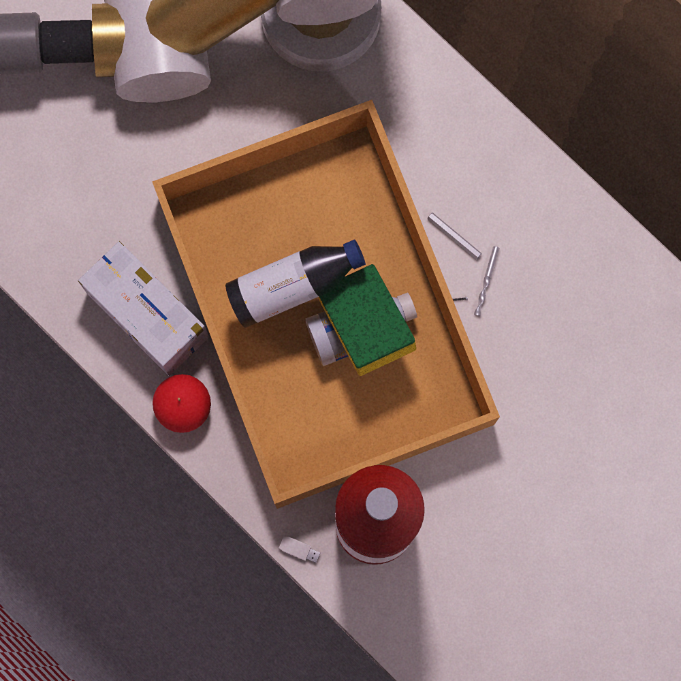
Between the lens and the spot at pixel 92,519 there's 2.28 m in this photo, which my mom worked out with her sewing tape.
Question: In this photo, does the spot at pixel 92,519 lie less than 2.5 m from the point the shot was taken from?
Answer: yep

